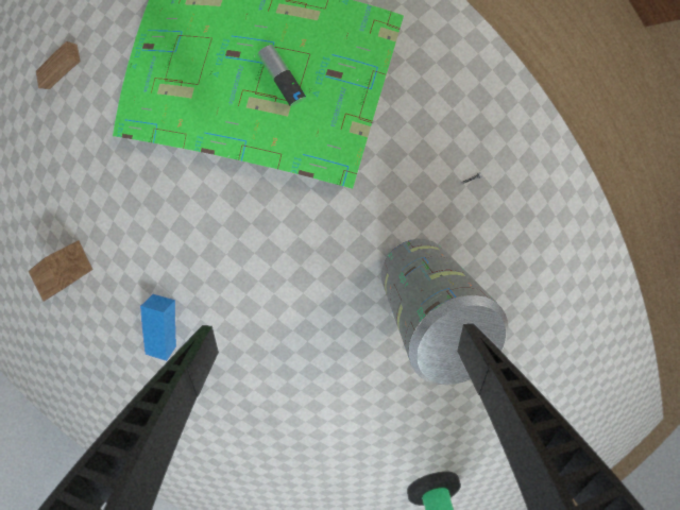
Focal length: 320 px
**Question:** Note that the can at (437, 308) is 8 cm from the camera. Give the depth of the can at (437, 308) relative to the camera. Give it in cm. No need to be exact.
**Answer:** No need to estimate: it's 8 cm.

